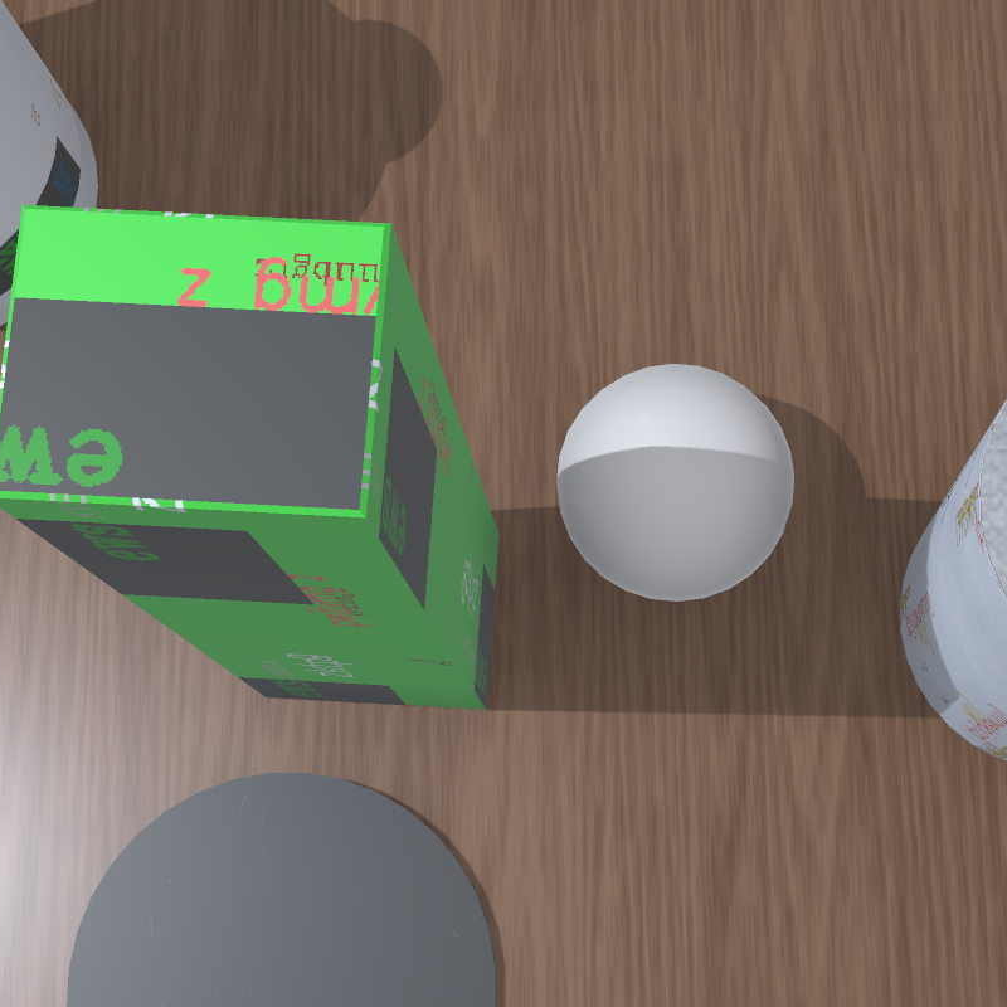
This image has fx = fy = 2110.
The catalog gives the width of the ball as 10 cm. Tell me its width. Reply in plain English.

10 cm wide.

